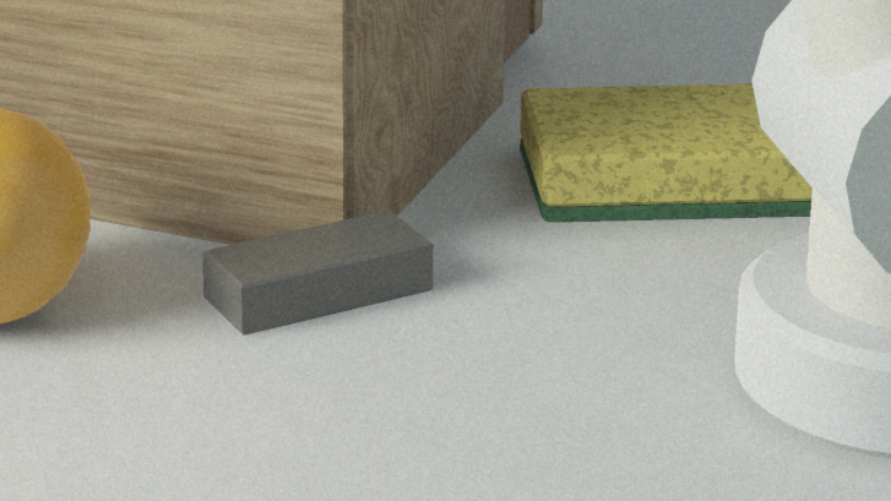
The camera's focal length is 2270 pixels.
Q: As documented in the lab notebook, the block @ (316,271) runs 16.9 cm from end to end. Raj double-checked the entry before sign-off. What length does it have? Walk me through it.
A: Physical size ≈ 16.9 cm (your figure)
No estimate is needed, so the answer is 16.9 cm.
